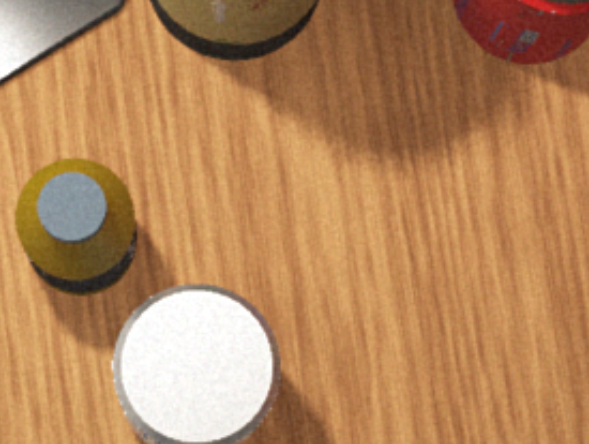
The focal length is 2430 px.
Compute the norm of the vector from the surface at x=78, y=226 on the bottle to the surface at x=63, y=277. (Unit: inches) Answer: 1.9 in
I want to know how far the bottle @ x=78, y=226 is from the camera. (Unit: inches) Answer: 41.6 in
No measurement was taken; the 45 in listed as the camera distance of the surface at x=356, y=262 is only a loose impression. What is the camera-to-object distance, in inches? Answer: 46.6 in
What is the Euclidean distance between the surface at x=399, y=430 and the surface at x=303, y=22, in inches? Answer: 7.9 in
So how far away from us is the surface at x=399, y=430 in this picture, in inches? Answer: 46.2 in
